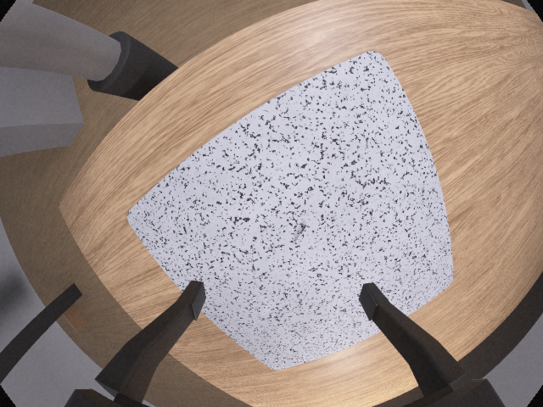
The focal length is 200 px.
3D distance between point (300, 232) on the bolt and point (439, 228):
8.3 inches
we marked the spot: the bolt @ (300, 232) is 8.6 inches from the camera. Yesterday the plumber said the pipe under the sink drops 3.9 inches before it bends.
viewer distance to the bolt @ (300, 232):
8.6 inches
